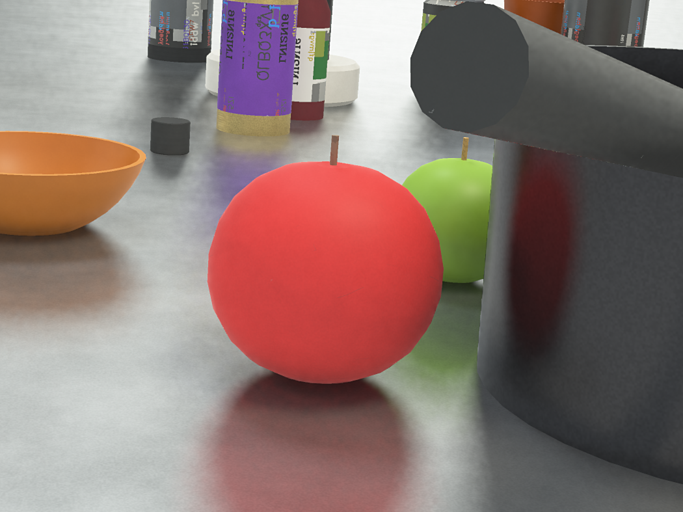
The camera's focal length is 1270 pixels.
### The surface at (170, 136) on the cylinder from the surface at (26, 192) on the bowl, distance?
Roughly 259 mm

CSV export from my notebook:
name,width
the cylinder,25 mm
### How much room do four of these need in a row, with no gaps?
100 mm

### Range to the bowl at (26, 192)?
Roughly 577 mm

